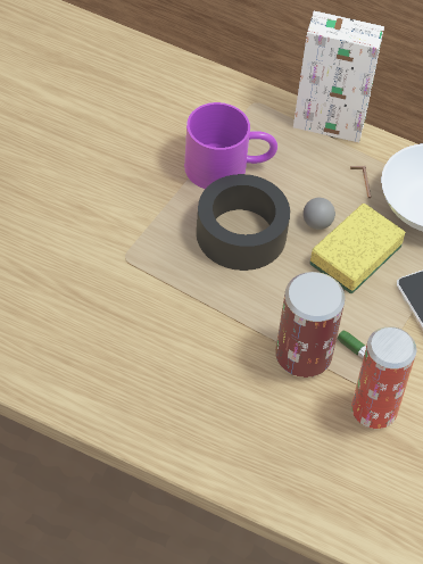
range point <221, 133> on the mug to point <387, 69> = 0.54 meters
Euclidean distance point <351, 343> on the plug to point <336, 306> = 0.12 meters
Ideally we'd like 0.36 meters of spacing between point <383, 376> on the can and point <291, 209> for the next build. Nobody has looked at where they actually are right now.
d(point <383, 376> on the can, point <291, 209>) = 0.34 meters
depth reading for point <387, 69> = 2.23 meters
